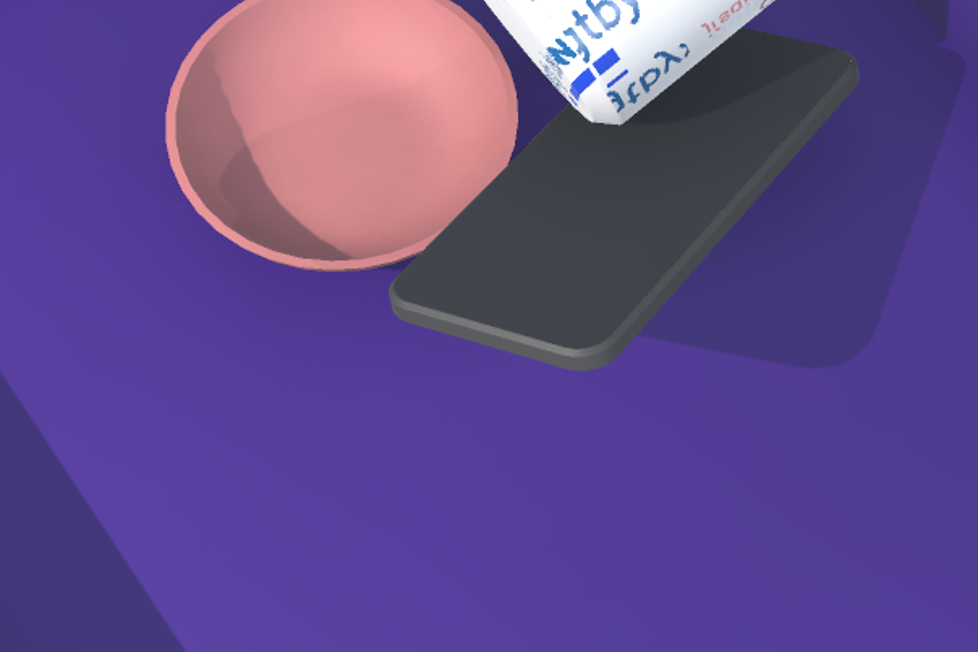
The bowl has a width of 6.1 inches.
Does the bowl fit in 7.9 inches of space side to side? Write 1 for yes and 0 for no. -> 1
